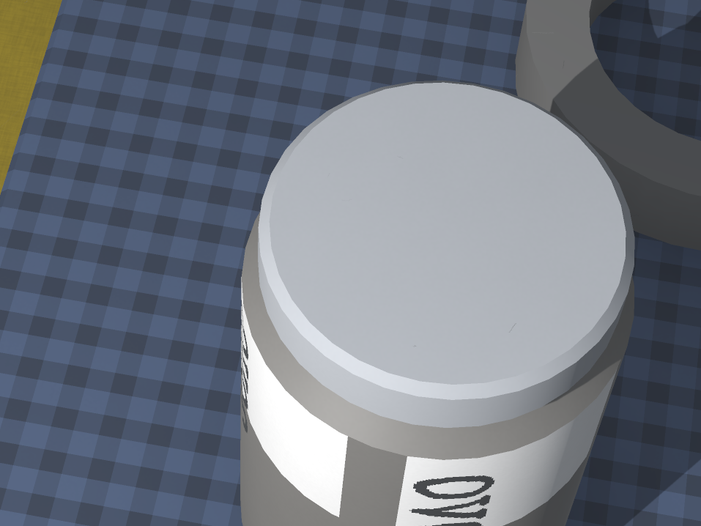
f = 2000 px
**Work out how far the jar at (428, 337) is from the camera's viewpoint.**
Approximately 0.358 m

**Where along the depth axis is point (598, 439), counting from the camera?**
Approximately 0.491 m

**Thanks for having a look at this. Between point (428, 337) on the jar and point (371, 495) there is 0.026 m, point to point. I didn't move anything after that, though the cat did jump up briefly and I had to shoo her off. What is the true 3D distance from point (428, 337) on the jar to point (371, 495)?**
0.026 m

